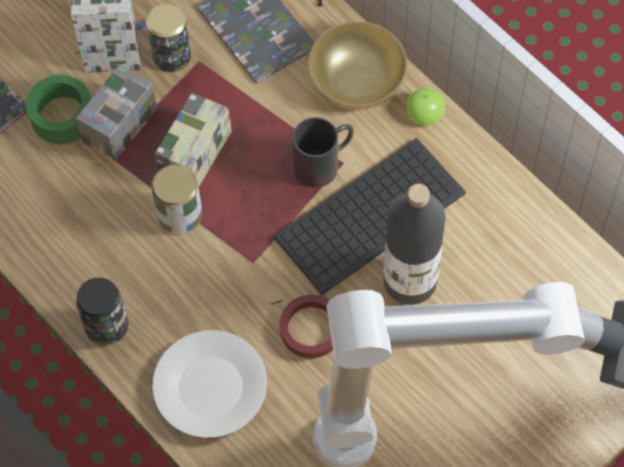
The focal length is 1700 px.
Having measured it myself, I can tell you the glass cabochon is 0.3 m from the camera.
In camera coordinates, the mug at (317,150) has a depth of 2.86 m.
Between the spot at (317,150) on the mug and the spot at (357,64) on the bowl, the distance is 0.18 m.
